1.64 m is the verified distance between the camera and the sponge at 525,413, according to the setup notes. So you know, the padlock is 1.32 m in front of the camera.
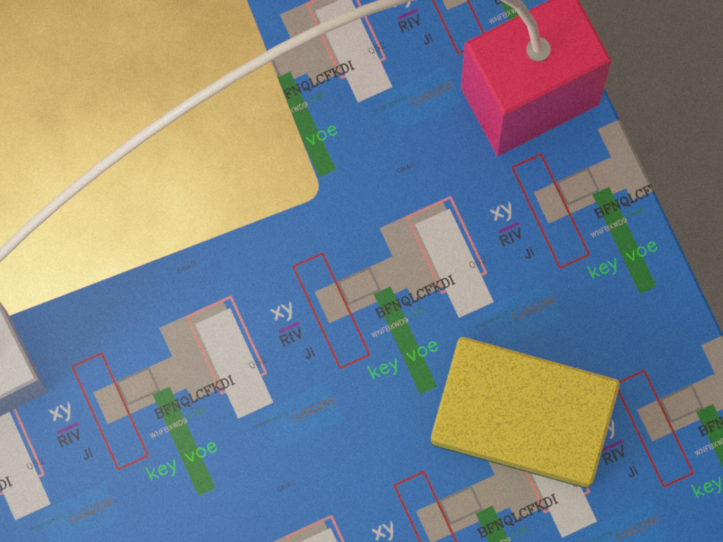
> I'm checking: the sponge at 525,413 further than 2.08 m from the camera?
no
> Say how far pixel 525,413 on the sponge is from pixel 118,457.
0.2 m
